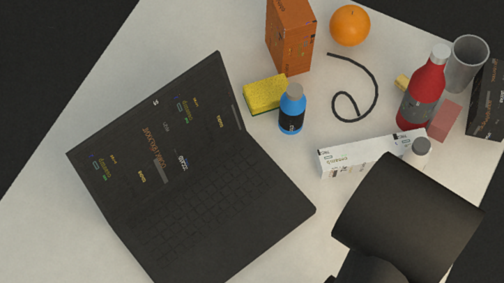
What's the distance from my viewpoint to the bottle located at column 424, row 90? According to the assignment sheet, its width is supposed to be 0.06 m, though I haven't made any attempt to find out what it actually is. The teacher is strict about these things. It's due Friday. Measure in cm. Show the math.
Physical size ≈ 5.8 cm
Edge pixels: (410, 81), (441, 95)
Size in the image = √((441 - 410)² + (95 - 81)²) = 34 px
Focal length ≈ 750 px
Depth = focal length · physical size / size in the image = 750 · 5.8 / 34 = 127.9 cm
